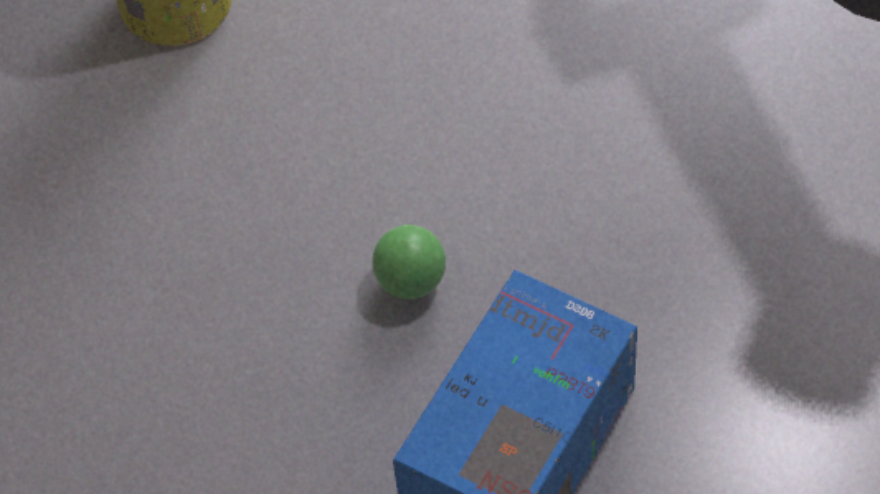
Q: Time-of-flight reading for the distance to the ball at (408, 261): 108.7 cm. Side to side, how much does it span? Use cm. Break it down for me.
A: Distance = 108.7 cm (as stated)
Edge pixels: (372, 261), (444, 261)
Span in pixels = 444 − 372 = 72 px
Focal length ≈ 2340 px
Actual span = distance × span in pixels ÷ focal length = 108.7 × 72 ÷ 2340 = 3.3 cm
